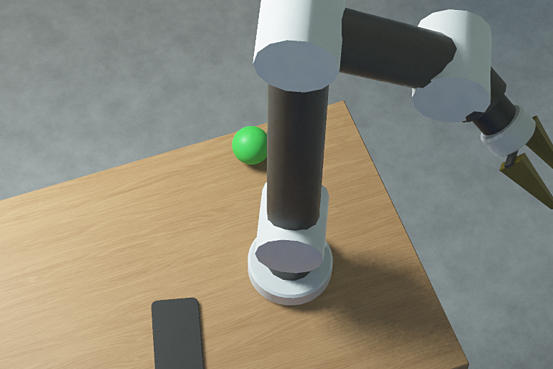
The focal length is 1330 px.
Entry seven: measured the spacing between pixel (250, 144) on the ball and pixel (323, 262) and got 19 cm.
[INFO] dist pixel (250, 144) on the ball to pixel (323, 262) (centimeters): 19
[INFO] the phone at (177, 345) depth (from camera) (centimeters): 164
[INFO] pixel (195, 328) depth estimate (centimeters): 166
